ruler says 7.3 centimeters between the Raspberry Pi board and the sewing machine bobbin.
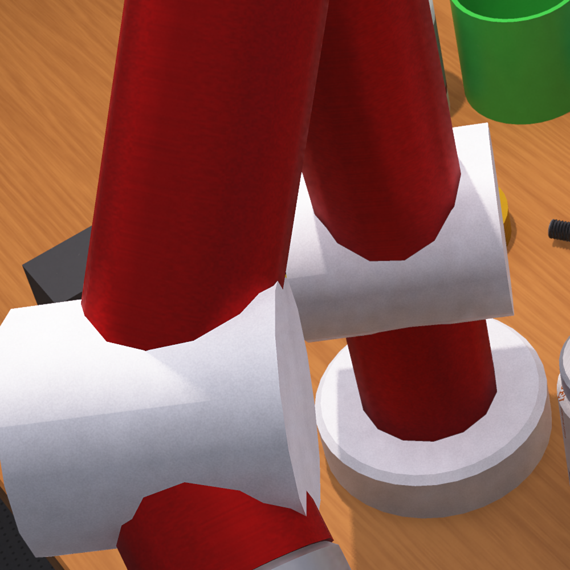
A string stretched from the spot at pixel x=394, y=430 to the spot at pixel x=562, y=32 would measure 30.7 centimeters.
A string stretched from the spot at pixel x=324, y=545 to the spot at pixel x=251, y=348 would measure 7.8 centimeters.
